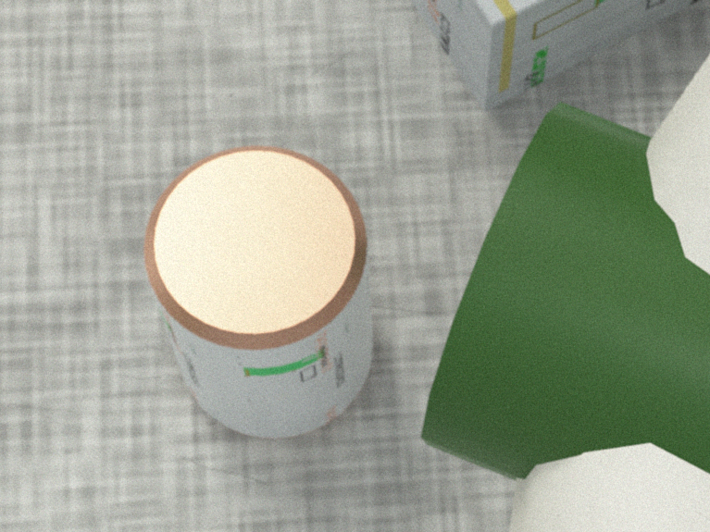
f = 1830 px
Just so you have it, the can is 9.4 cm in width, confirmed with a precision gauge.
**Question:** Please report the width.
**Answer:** 9.4 cm

